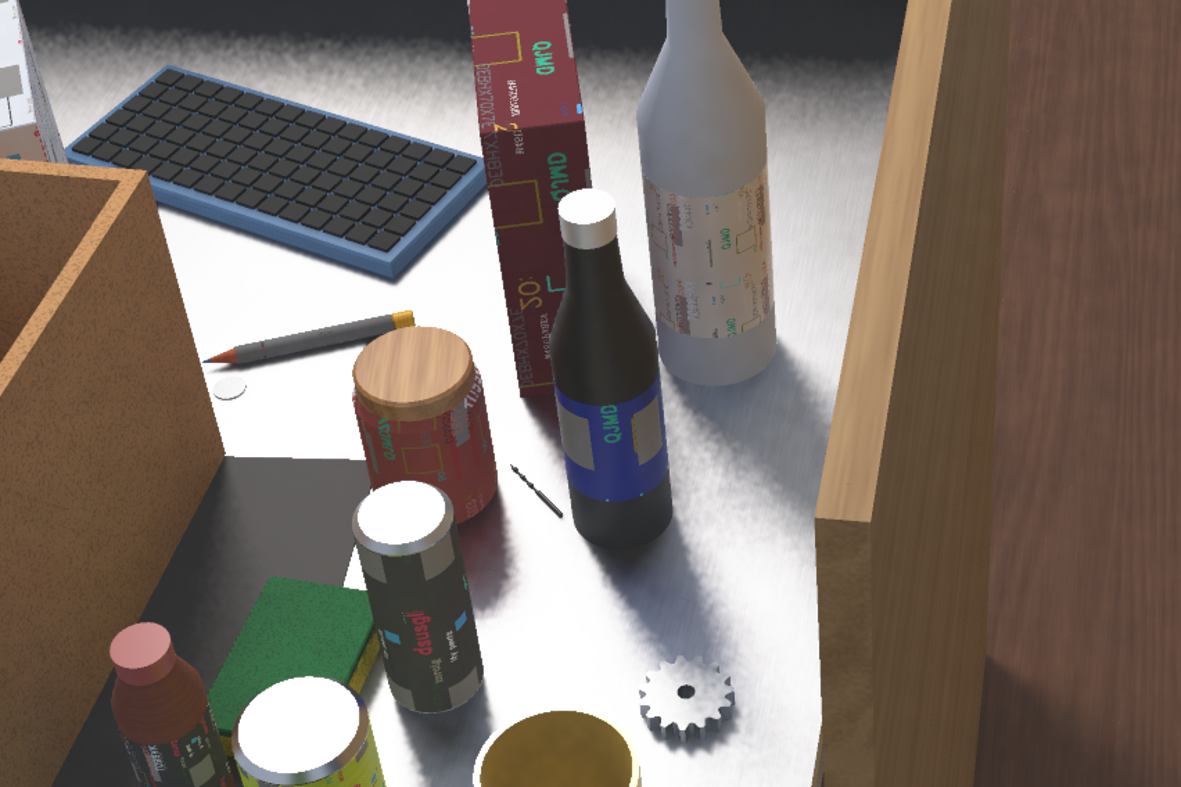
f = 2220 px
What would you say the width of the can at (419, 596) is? around 2 inches
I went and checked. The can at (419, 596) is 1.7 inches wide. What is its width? 1.7 inches
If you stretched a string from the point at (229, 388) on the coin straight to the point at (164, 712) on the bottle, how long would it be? around 11.8 inches
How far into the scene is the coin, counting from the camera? around 47.3 inches
